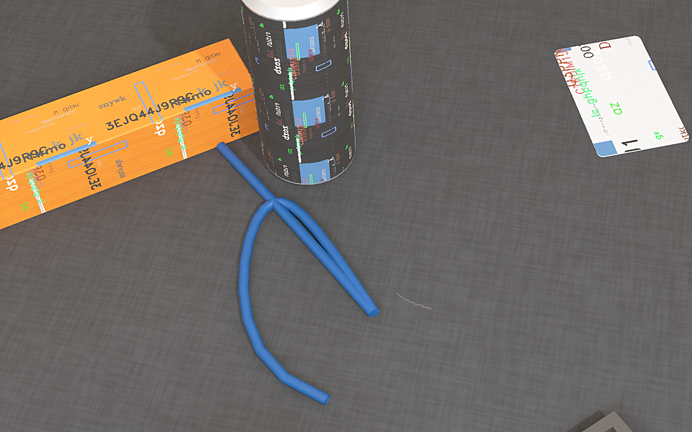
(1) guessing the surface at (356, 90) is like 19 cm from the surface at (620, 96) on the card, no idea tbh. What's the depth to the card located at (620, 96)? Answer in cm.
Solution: About 70.2 cm.
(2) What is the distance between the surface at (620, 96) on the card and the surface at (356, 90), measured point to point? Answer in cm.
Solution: About 15.5 cm.
